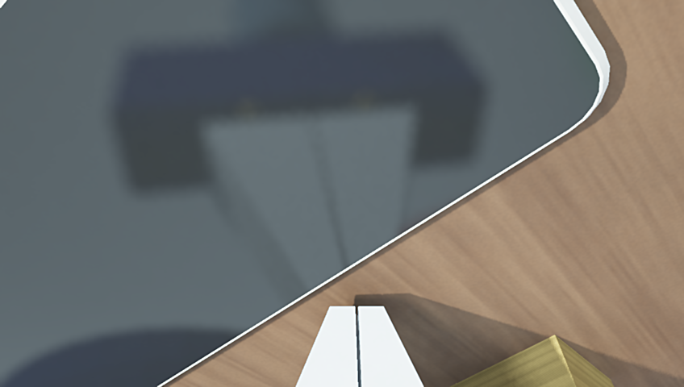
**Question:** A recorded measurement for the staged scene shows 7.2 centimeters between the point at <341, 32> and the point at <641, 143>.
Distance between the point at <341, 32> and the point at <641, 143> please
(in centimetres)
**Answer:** 7.2 centimeters.

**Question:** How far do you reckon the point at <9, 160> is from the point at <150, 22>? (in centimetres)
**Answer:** 3.7 centimeters.

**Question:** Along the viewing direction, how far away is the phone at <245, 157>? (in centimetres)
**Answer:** 10.5 centimeters.

